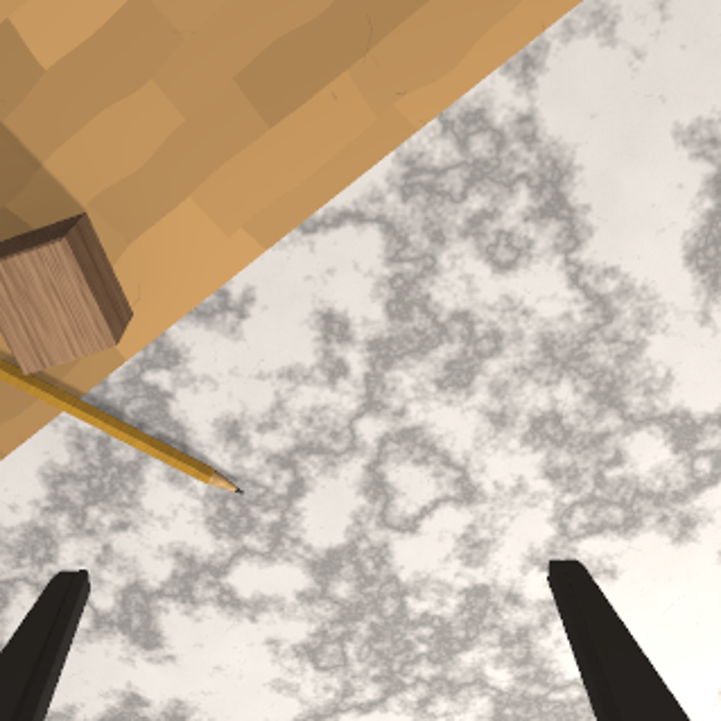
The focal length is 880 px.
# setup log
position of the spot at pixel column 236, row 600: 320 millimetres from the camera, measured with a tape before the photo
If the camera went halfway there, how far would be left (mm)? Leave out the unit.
160
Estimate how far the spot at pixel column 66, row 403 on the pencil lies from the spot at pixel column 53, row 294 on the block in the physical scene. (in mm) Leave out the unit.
48
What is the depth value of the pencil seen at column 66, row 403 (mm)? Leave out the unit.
276
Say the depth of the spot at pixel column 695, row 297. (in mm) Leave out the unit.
273
